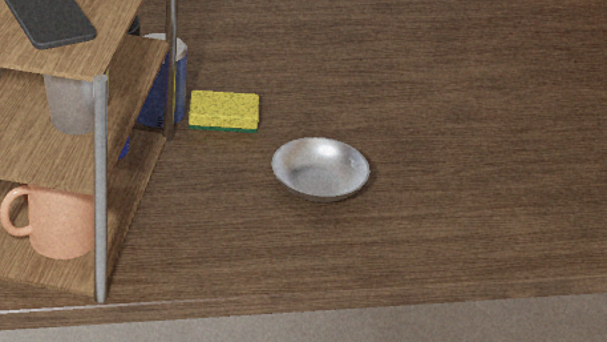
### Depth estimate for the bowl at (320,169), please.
Approximately 1.74 metres.

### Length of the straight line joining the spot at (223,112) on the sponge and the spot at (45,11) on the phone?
About 0.42 metres, straight-line.

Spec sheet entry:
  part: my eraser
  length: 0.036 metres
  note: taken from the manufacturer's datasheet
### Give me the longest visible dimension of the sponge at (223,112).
around 0.09 metres

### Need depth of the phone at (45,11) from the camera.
Approximately 1.45 metres.

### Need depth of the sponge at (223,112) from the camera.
1.8 metres or so.

